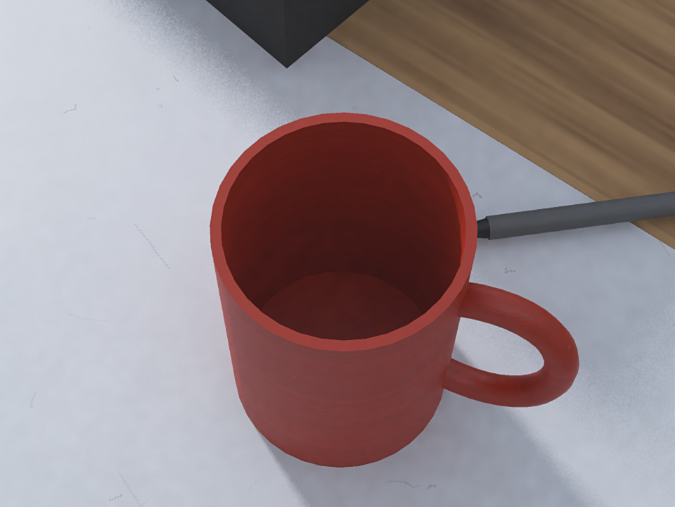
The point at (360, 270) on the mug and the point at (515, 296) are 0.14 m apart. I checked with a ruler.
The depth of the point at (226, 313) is 0.494 m.
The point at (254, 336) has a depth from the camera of 0.474 m.
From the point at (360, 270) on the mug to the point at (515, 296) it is 0.14 m.
